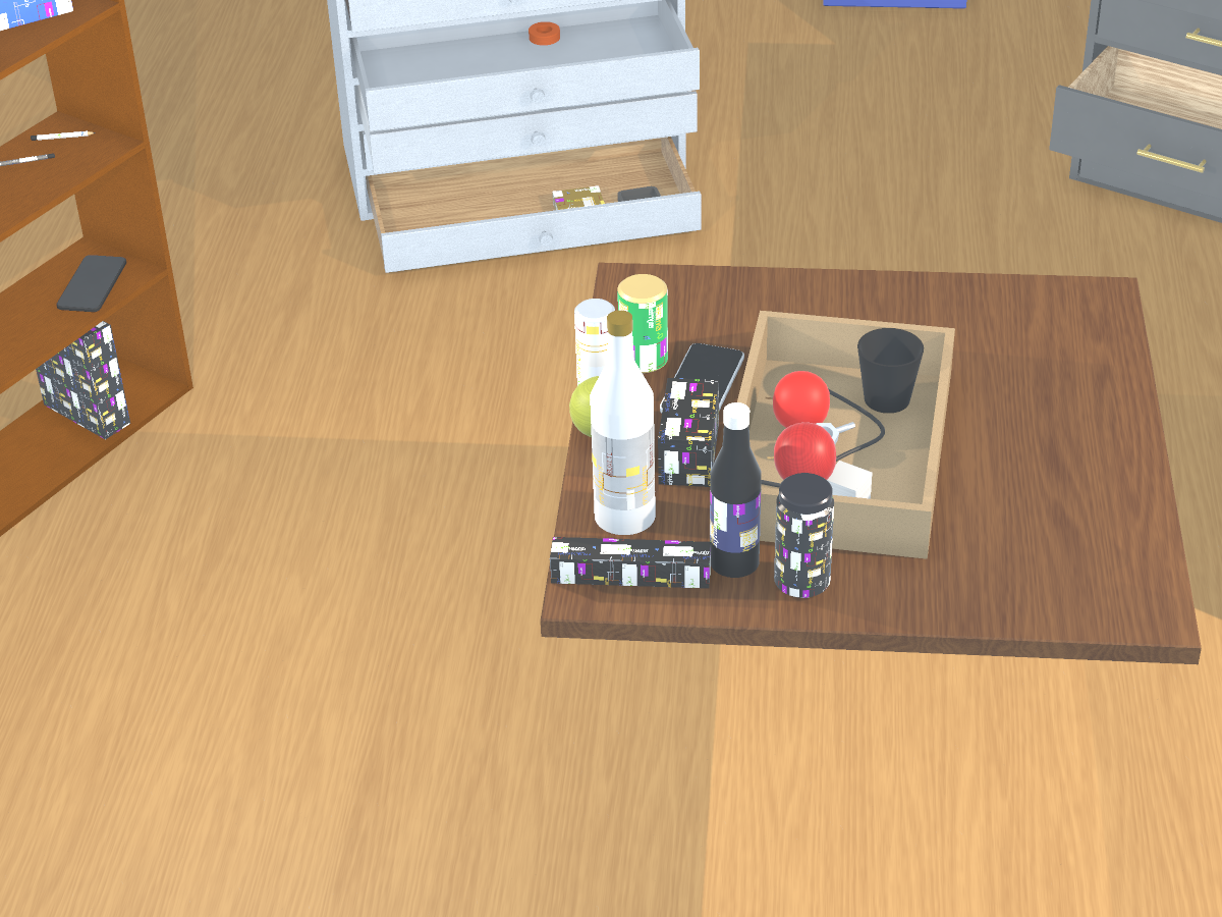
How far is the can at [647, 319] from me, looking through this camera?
293 cm
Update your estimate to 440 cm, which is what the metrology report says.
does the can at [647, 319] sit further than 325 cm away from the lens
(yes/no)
Yes
